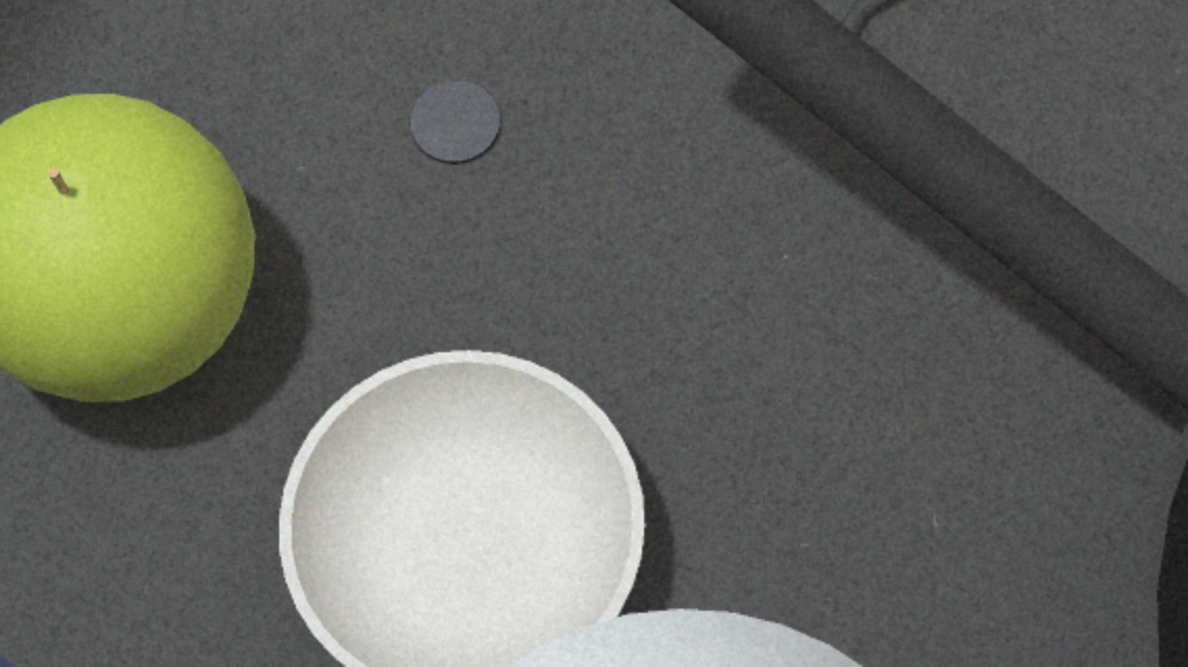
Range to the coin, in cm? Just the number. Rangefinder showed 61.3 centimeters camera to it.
61.3
